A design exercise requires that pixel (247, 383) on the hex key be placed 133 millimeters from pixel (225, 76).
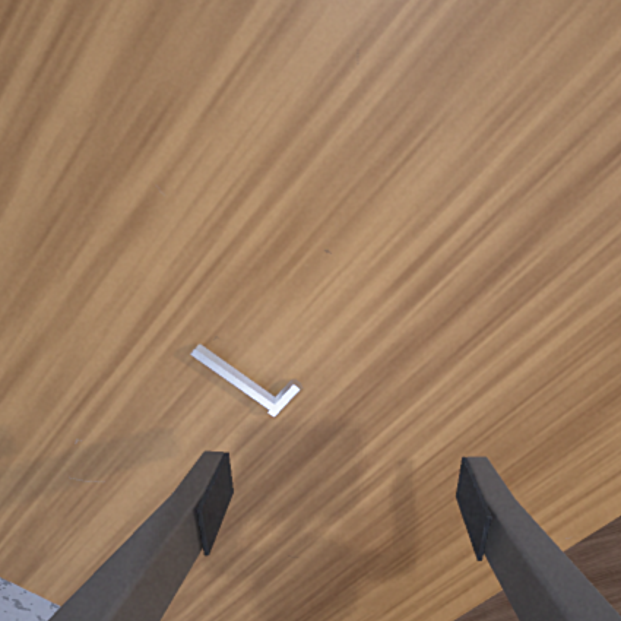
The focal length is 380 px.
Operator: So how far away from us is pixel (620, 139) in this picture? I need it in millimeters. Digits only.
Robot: 140
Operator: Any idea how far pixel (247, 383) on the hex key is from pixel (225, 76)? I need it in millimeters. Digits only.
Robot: 123
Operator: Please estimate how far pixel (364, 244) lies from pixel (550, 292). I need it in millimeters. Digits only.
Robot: 86
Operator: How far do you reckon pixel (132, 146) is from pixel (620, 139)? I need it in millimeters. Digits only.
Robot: 188
